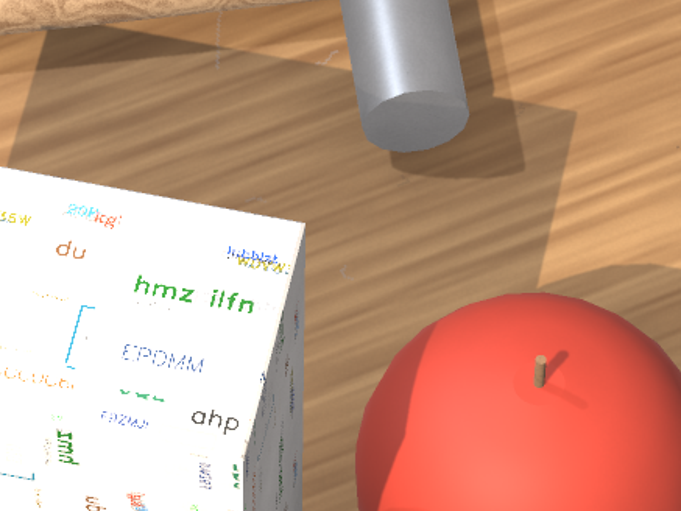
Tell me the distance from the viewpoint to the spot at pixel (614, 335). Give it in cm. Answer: 127.8 centimeters
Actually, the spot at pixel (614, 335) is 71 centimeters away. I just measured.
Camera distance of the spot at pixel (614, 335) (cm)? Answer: 71 centimeters
